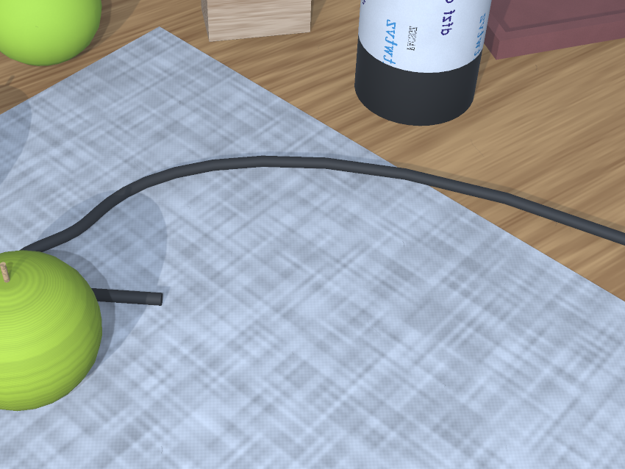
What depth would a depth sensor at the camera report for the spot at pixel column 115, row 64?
About 25.9in.
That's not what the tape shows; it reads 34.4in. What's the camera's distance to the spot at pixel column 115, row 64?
34.4in.
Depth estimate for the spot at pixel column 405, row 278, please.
About 28.1in.
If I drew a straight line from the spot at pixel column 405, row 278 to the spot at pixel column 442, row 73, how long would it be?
About 7in.
